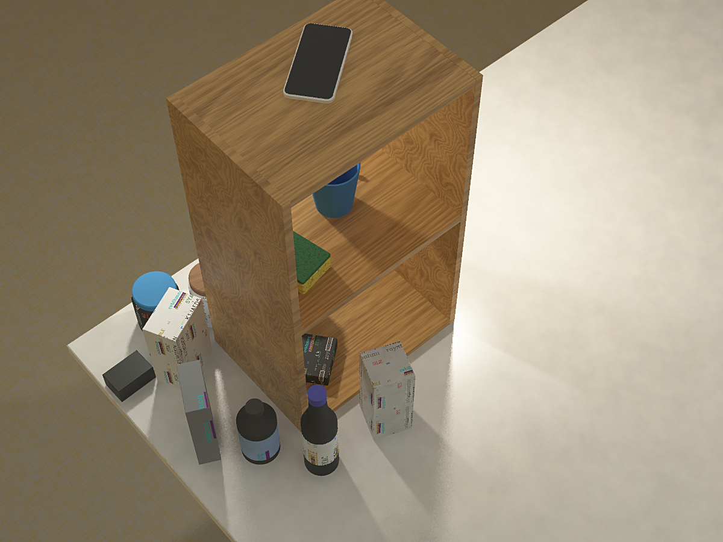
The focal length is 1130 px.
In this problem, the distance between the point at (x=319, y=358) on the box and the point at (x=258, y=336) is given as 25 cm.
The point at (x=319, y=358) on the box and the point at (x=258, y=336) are 25 cm apart.
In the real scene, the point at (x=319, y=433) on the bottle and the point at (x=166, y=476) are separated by 125 cm, point to point.
